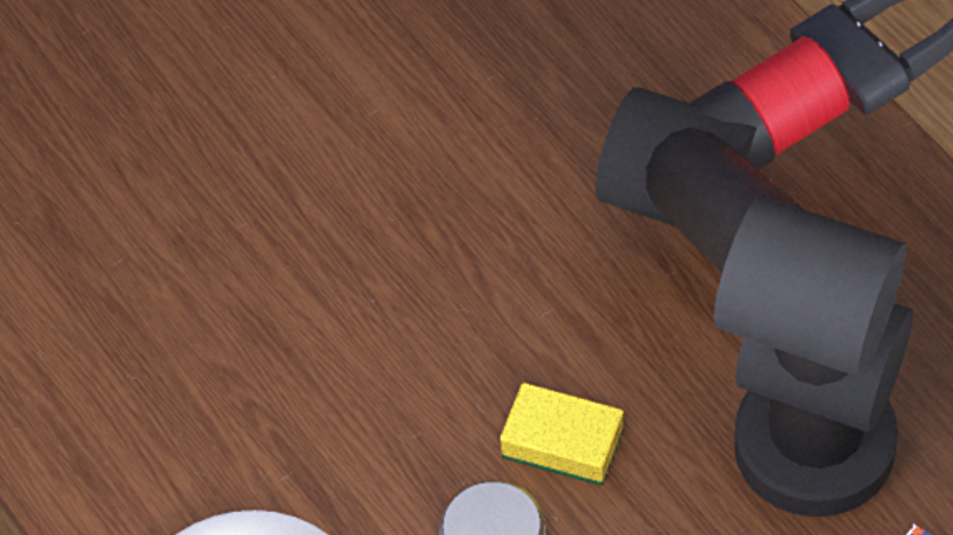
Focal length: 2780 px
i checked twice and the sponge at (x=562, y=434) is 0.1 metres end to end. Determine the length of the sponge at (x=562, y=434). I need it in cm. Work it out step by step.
Physical span ≈ 10.0 cm (your figure)
So the length is 10.0 cm.
